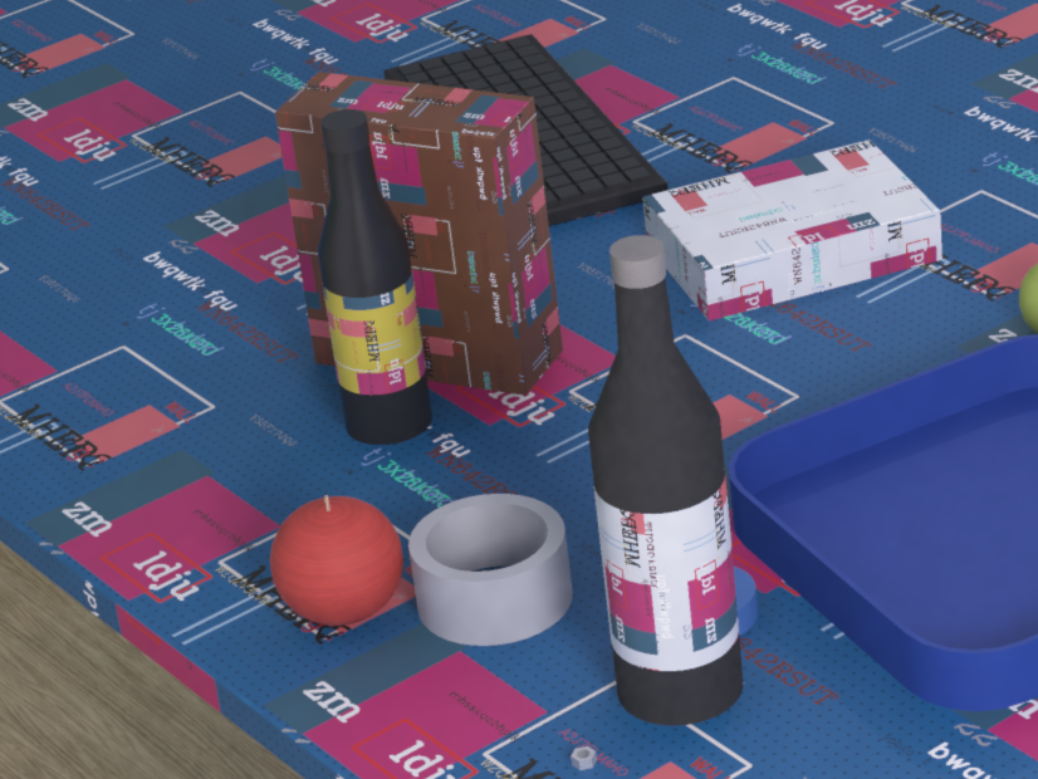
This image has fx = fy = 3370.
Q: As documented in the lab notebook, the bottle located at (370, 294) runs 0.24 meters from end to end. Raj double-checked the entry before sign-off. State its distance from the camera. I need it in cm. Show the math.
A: True size = 24.0 cm, as given
Edges: (343, 109), (391, 444)
Size in the image = √((391 - 343)² + (444 - 109)²) = 338 px
Distance = focal length × true size / size in the image = 3370 × 24.0 / 338 = 239.3 cm
